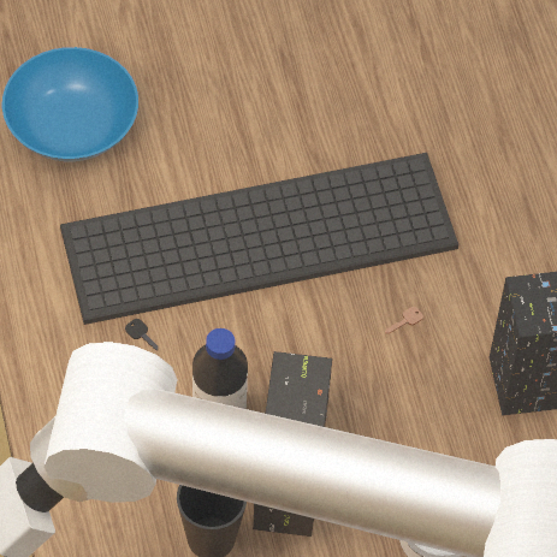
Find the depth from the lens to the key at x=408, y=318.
The camera is 8.9 feet from the key at x=408, y=318.
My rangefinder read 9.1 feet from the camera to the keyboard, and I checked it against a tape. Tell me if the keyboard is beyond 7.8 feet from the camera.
yep
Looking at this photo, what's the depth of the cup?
That's 8.5 feet.
